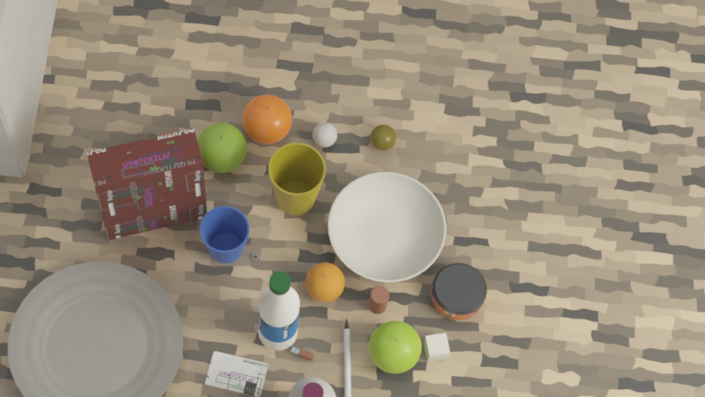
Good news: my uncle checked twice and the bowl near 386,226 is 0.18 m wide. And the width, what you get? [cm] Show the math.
Actual size = 18.0 cm (your figure)
There's nothing to calculate: the width is 18.0 cm.
